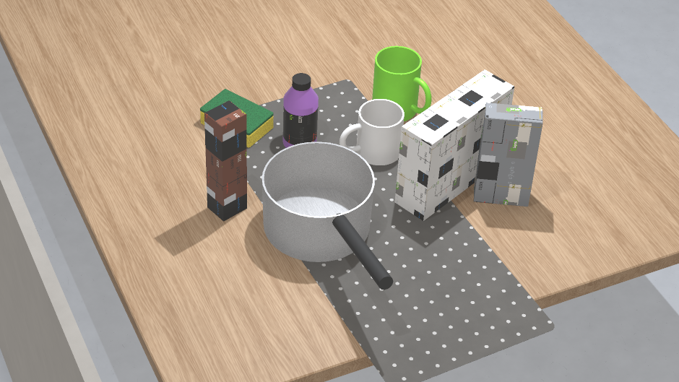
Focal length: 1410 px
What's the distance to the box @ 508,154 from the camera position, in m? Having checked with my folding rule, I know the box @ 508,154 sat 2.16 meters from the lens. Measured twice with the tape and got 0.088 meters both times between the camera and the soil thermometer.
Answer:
2.16 meters
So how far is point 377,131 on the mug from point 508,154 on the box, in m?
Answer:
approximately 0.22 meters
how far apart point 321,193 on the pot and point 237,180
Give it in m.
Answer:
approximately 0.15 meters
